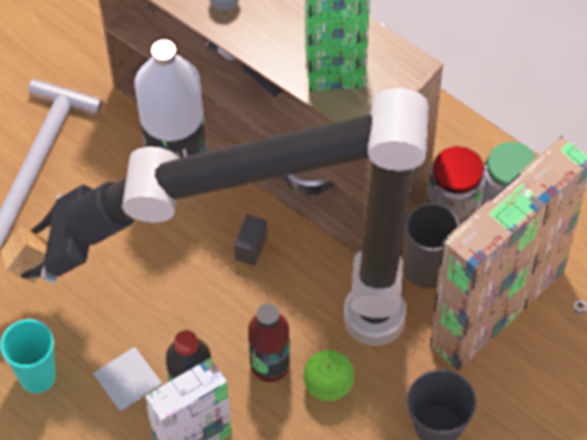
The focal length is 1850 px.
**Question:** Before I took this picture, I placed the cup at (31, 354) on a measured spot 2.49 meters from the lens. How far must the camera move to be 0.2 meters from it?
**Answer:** 2.29 meters.

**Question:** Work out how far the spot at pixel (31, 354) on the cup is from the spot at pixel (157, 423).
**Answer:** About 0.26 meters.

